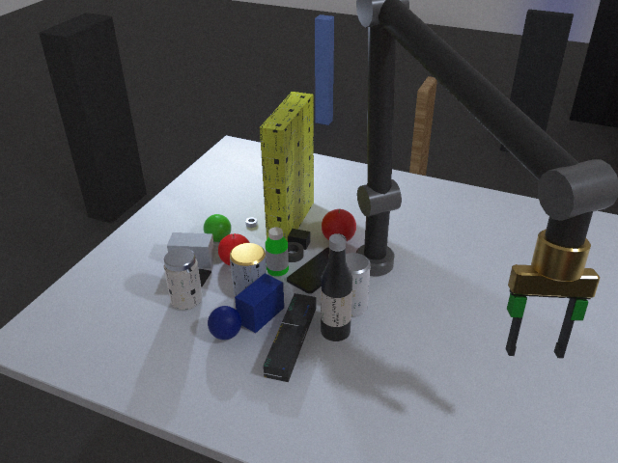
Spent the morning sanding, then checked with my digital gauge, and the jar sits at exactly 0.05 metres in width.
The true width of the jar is 0.05 metres.
